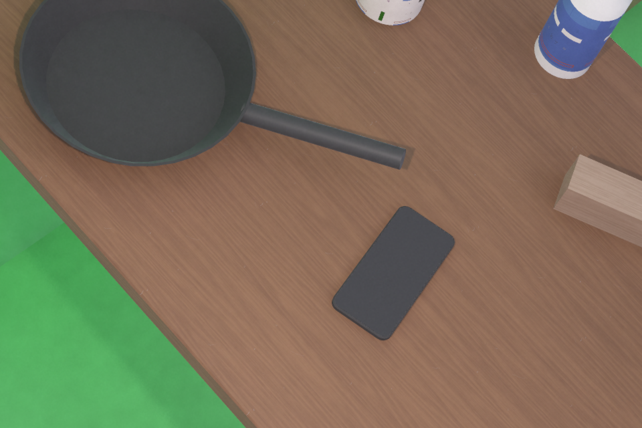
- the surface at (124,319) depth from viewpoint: 2.37 m
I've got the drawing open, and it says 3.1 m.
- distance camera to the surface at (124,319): 3.1 m
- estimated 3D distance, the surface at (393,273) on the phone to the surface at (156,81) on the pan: 0.42 m
